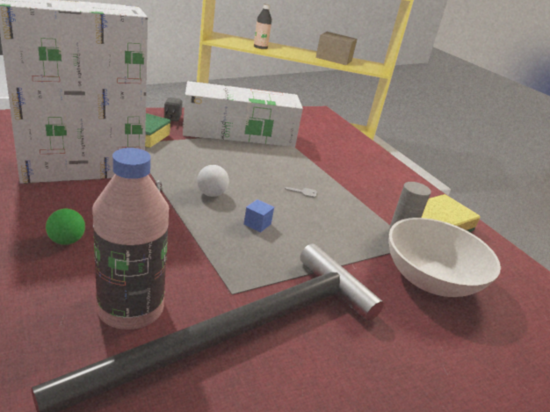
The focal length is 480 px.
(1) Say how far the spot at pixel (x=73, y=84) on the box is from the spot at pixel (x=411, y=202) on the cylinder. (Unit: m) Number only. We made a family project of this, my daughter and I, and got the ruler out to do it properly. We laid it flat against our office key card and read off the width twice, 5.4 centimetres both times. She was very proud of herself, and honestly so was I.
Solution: 0.453
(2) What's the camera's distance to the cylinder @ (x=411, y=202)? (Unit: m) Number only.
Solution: 0.629
